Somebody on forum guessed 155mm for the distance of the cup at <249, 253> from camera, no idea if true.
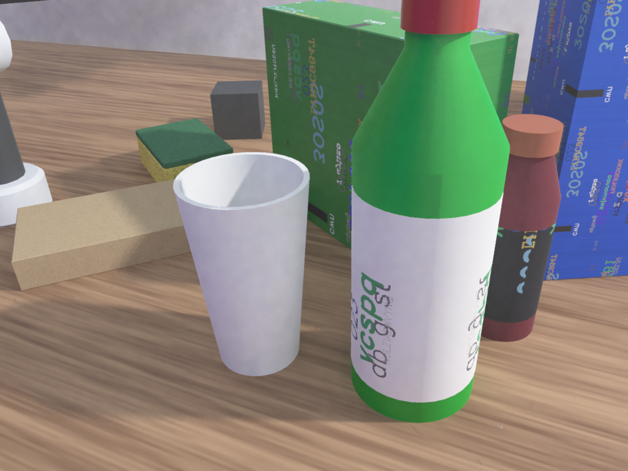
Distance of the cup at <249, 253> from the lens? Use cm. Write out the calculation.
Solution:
True size ≈ 5.7 cm
Edges: (199, 277), (304, 247)
Apparent size = sqrt((304 - 199)^2 + (277 - 247)^2) = 109 px
Focal length ≈ 560 px
Depth = focal length * true size / apparent size = 560 * 5.7 / 109 = 29.3 cm
